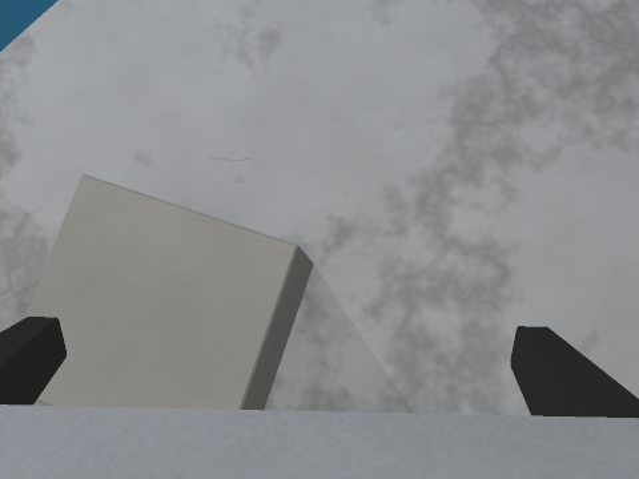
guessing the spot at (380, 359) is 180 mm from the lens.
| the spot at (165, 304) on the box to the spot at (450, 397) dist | 143 mm |
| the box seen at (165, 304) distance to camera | 171 mm |
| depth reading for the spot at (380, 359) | 242 mm |
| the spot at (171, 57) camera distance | 269 mm |
